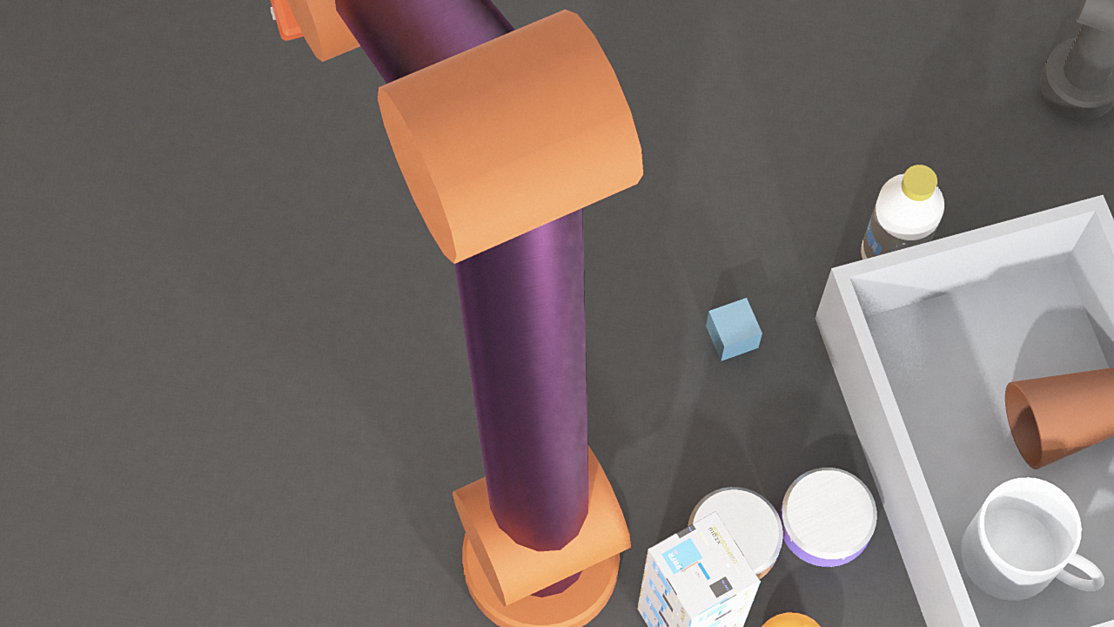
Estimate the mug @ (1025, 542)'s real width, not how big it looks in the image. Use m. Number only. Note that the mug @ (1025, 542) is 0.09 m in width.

0.09

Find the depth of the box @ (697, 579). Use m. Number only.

1.46

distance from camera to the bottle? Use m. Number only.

1.64

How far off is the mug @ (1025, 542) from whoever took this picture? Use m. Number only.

1.65

